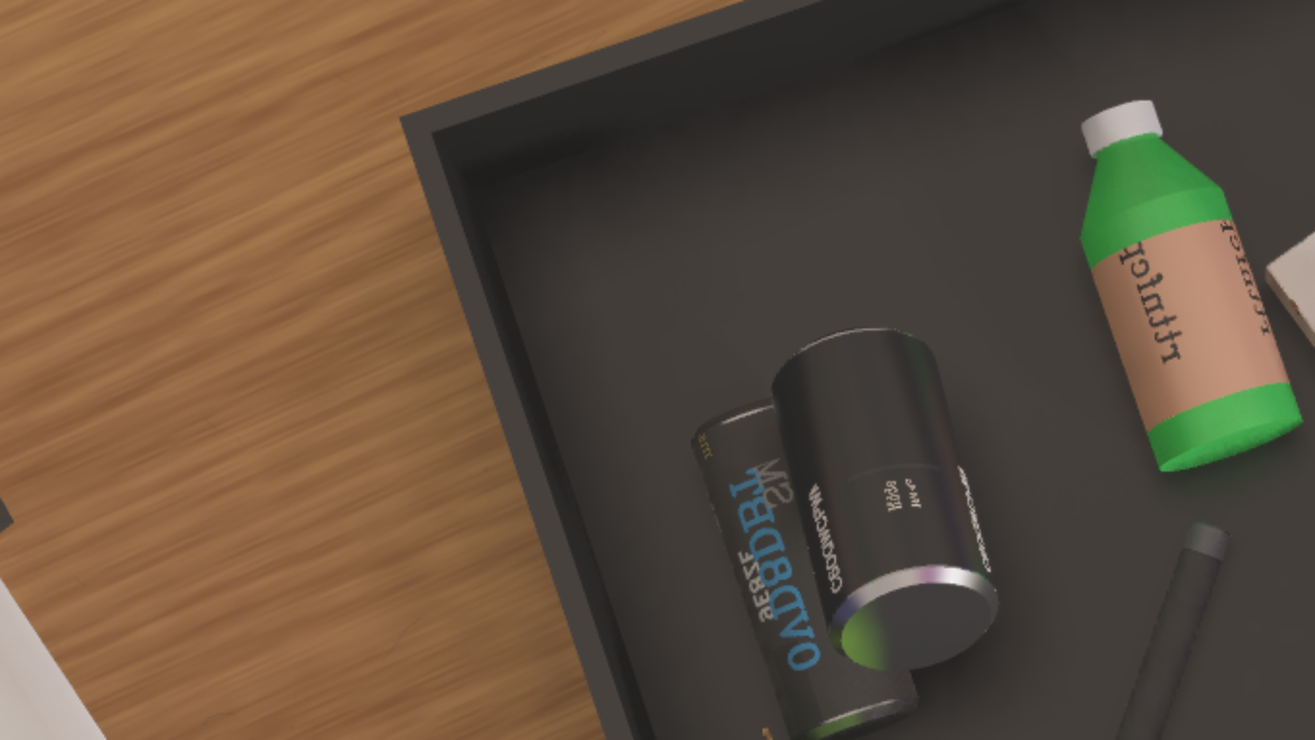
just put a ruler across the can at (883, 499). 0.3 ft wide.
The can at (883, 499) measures 0.3 ft across.
